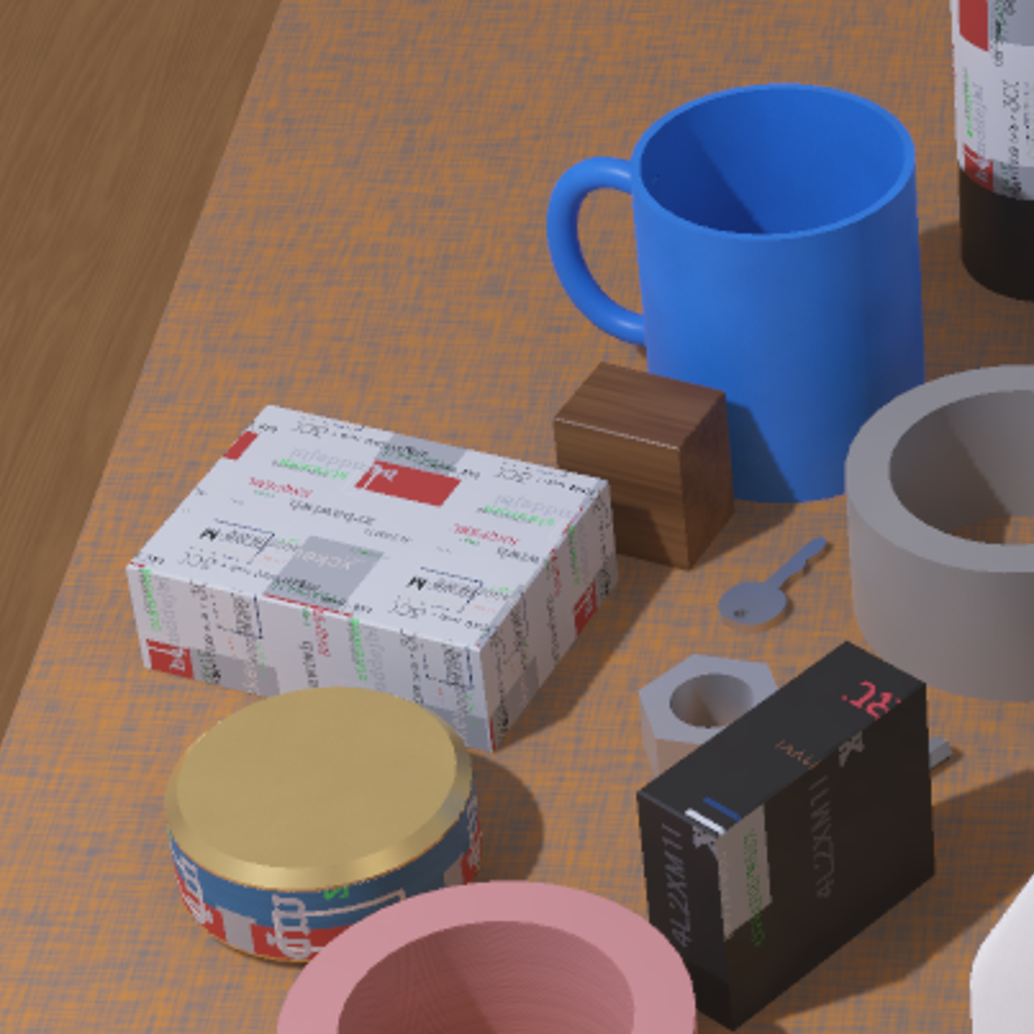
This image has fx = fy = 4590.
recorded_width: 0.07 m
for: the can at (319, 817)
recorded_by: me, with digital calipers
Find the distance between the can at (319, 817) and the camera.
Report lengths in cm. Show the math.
Real size ≈ 7.0 cm (as stated)
Edges: (179, 880), (464, 745)
Apparent size = √((464 − 179)² + (880 − 745)²) = 315 px
Distance = focal length × real size ÷ apparent size = 4590 × 7.0 ÷ 315 = 102.0 cm
